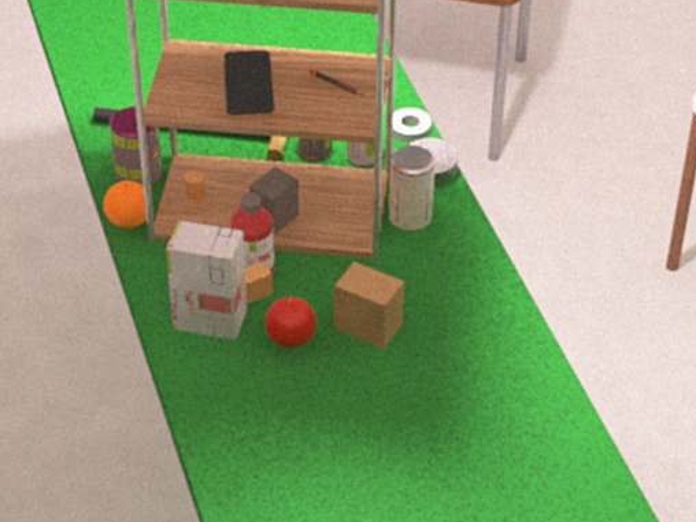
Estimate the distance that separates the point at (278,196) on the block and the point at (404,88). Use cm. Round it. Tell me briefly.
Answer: Just about 42 cm.
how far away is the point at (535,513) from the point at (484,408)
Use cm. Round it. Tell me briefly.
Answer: 19 cm
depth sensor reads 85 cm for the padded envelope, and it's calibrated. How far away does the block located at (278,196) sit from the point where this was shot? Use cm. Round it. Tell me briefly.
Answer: About 268 cm.
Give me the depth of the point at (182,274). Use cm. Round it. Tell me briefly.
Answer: Around 251 cm.
